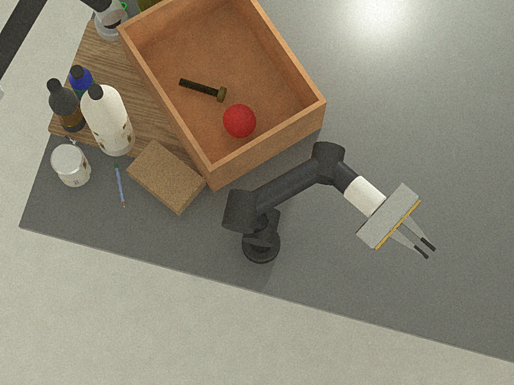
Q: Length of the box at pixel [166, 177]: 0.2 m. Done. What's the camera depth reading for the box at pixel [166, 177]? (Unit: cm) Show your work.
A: True size: about 20.0 cm (given)
Endpoints: (138, 154), (193, 198)
Size in pixels = sqrt((193 - 138)^2 + (198 - 154)^2) = 70 px
Focal length: about 970 px
Depth = focal length * true size / size in pixels = 970 * 20.0 / 70 = 277.1 cm
